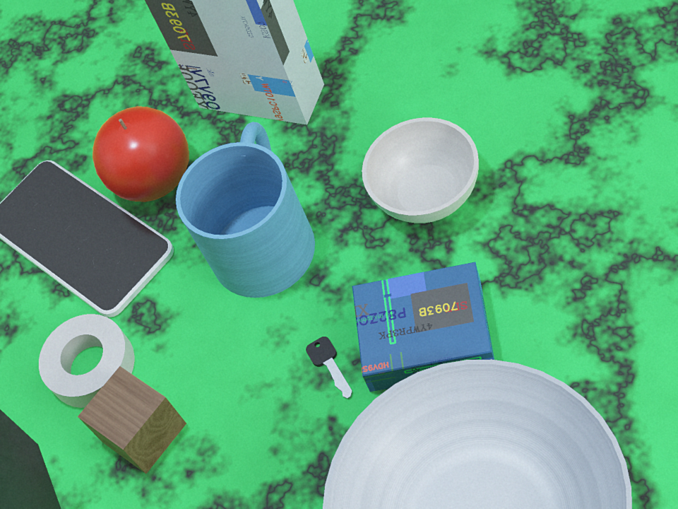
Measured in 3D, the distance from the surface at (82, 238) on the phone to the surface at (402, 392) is 0.298 meters.
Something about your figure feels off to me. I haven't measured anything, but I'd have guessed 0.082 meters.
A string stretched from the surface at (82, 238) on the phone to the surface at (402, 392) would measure 0.298 meters.
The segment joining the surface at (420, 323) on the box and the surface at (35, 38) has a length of 0.465 meters.
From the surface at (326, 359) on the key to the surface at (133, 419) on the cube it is 0.136 meters.
